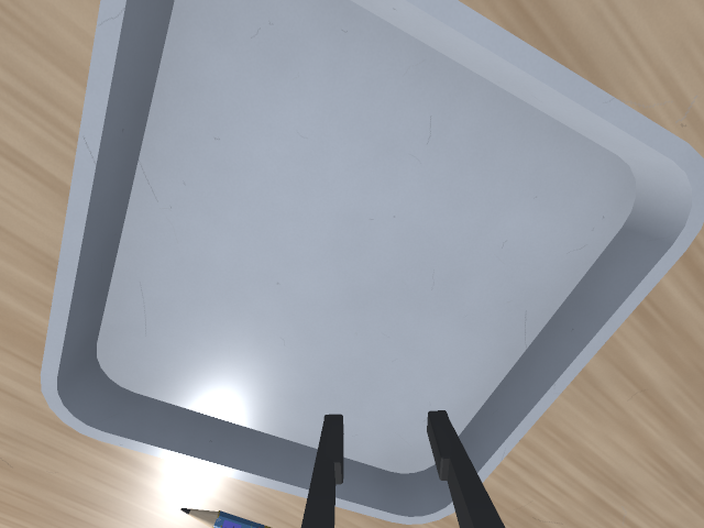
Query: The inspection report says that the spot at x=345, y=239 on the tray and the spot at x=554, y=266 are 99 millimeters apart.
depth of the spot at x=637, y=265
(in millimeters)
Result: 137 millimeters.
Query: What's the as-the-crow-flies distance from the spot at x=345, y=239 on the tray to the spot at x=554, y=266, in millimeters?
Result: 99 millimeters.
